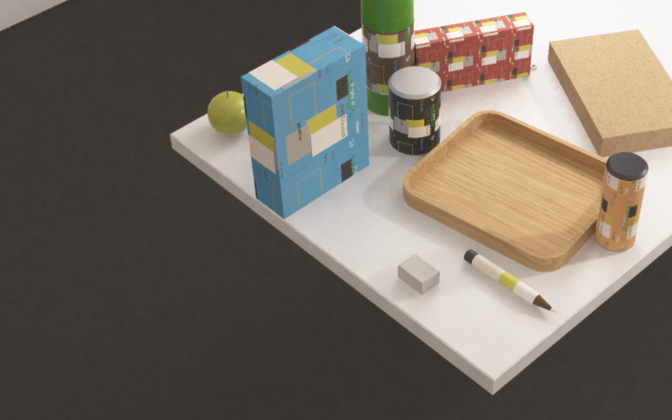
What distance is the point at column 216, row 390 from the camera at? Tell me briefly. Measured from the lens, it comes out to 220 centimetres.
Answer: Using the given value, 220 centimetres.
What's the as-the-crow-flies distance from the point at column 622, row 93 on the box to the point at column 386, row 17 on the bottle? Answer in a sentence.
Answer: It comes to 37 centimetres.
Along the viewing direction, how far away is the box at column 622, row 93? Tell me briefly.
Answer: 170 centimetres.
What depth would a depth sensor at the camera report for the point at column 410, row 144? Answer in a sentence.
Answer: The camera is 165 centimetres from the point at column 410, row 144.
